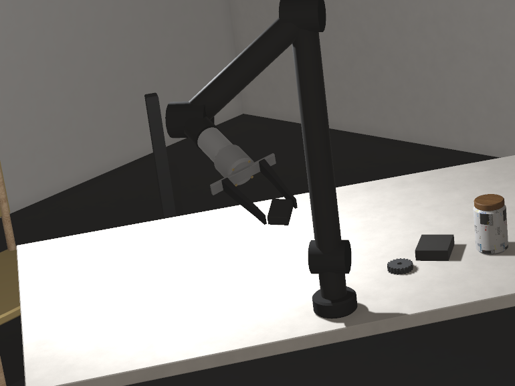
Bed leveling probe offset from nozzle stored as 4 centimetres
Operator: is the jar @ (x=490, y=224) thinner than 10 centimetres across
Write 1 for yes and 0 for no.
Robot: 1
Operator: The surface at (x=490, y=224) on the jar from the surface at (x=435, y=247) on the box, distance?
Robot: Looks like 13 centimetres.
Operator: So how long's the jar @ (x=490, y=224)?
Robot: Estimated 13 centimetres.
